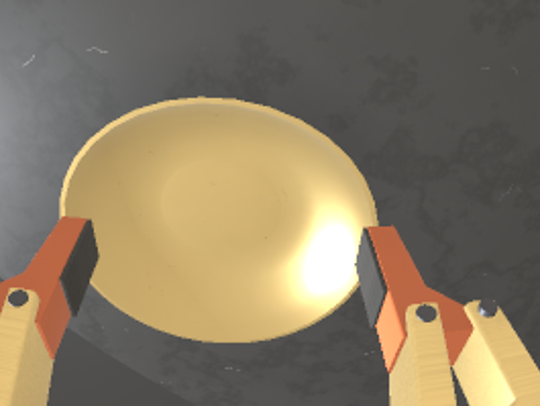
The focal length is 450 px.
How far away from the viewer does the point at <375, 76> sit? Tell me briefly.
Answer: The camera depth at the point at <375, 76> is 24.1 centimetres.
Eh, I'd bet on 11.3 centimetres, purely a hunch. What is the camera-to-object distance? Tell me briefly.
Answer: The depth of the point at <375, 76> is 24.1 centimetres.
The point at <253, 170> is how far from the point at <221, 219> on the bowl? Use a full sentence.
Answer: The vector from the point at <221, 219> on the bowl to the point at <253, 170> has a length of 4.4 centimetres.
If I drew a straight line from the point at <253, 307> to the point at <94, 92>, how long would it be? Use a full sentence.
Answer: Measured in 3D, the distance from the point at <253, 307> to the point at <94, 92> is 18.3 centimetres.
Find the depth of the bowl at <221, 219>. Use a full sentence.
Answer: The distance between the lens and the bowl at <221, 219> is 29.5 centimetres.
